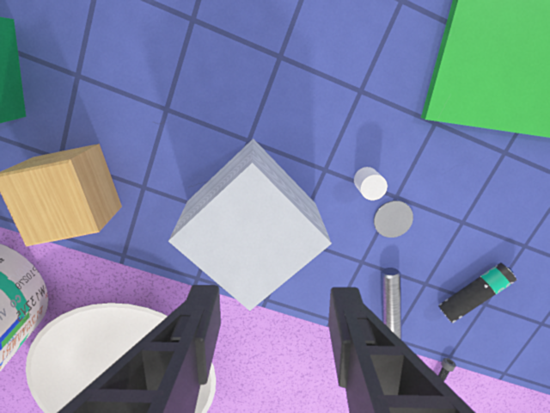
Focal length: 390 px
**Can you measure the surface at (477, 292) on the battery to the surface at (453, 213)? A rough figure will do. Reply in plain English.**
Straight line: 2 inches.

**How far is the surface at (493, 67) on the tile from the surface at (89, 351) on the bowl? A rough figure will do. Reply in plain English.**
It comes to 12 inches.

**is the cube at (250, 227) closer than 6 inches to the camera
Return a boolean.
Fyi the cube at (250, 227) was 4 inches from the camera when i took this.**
true

